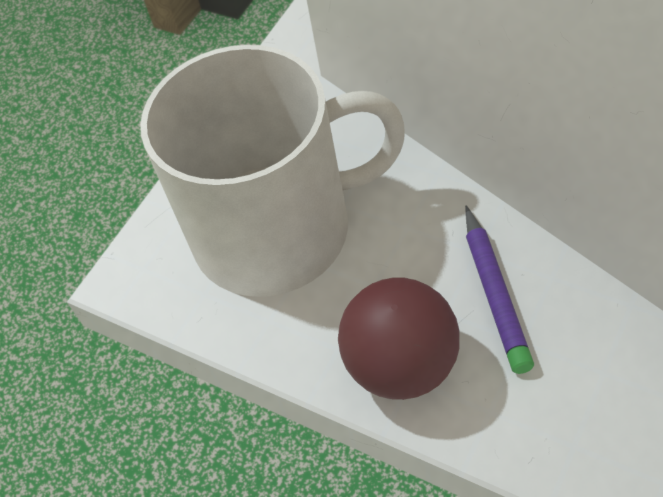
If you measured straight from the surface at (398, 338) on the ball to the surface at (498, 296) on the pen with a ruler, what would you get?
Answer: 3in
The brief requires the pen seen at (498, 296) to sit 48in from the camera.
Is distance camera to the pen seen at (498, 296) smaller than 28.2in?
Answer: yes
